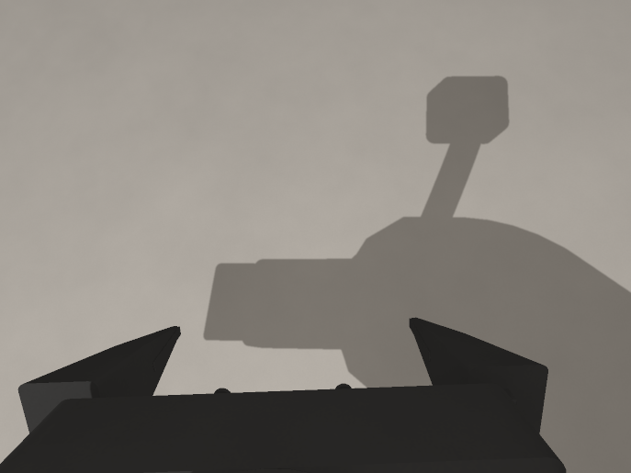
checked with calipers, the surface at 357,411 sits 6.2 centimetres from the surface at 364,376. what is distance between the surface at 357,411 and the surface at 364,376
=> 6.2 centimetres
